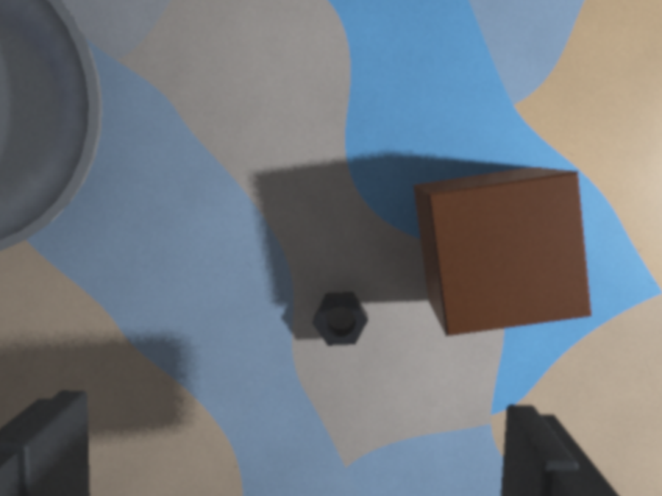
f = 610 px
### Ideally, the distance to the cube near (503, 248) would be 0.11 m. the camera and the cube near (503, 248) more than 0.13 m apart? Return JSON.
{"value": true}

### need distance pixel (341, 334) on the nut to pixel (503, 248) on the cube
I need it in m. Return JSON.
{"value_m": 0.07}

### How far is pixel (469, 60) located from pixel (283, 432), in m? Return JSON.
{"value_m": 0.14}

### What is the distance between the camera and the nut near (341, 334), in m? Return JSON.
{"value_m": 0.2}

